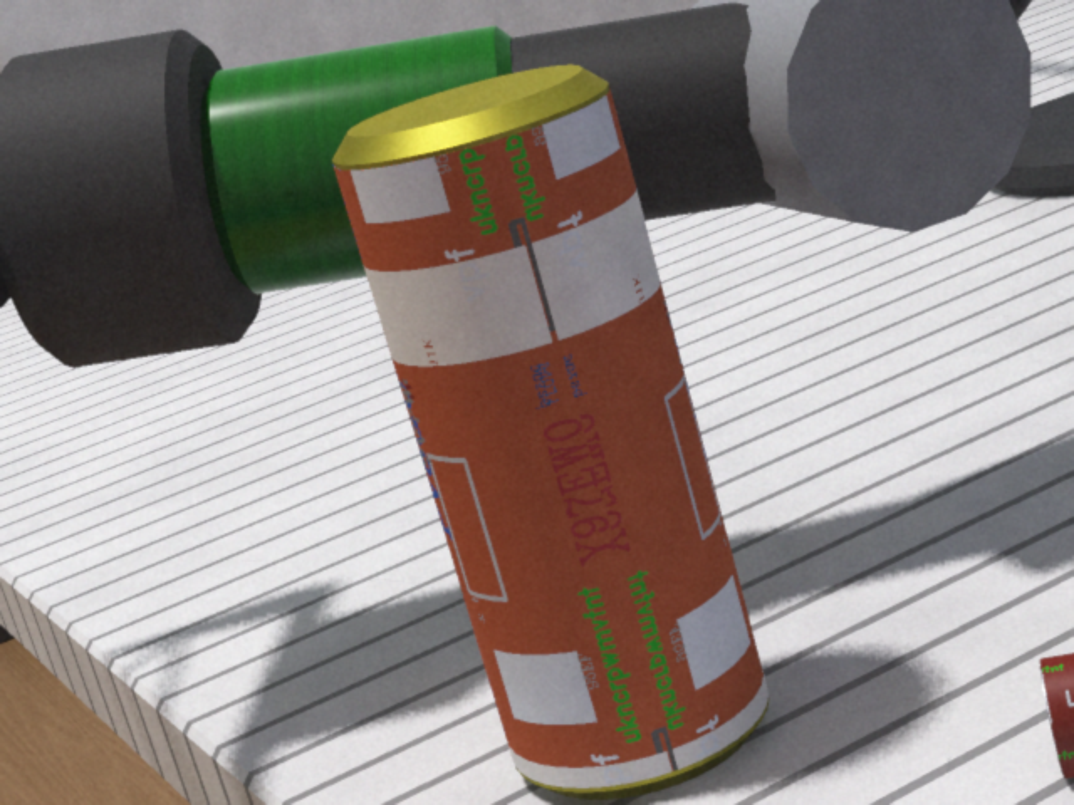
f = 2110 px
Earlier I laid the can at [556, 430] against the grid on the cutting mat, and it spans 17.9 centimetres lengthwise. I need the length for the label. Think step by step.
Actual size = 17.9 cm (given)
So the length is 17.9 cm.
